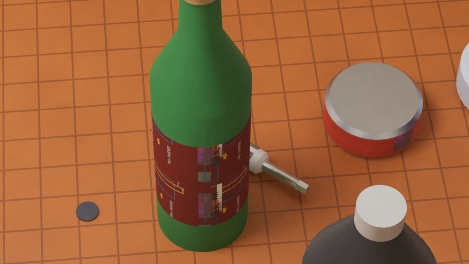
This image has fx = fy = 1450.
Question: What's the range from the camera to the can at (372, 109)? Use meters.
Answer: 1.2

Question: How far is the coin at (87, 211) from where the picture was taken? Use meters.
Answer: 1.2

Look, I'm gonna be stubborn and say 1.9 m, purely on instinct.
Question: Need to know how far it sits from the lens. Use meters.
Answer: 1.2

